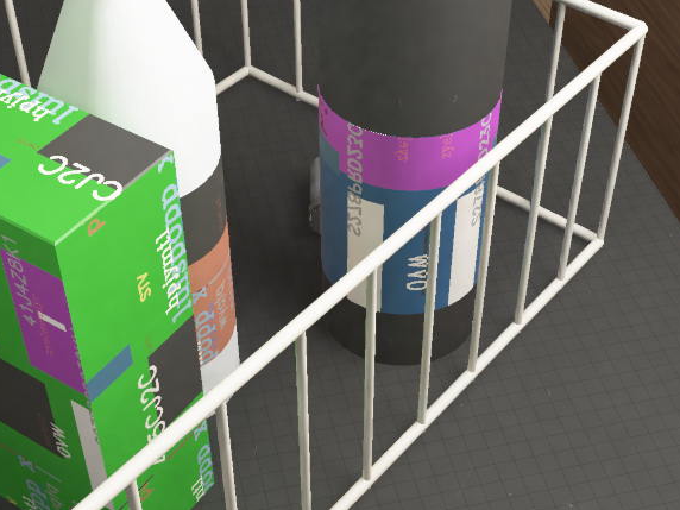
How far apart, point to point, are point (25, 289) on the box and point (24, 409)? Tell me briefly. About 8.6 centimeters apart.
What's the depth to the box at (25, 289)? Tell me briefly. Around 44.1 centimeters.
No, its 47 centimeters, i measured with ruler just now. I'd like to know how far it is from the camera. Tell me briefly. 47 centimeters from the camera.
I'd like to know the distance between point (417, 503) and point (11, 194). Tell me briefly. Straight line: 27.8 centimeters.
